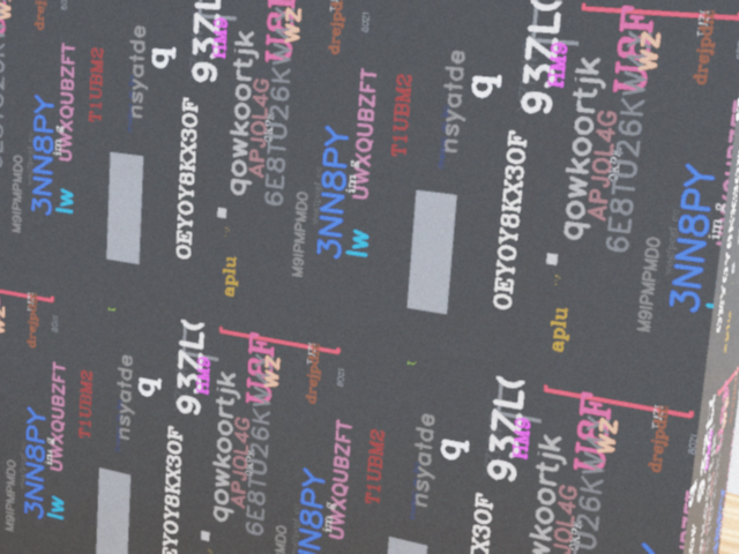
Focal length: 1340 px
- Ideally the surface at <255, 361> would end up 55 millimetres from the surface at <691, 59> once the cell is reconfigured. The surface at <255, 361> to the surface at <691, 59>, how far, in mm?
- 122 millimetres
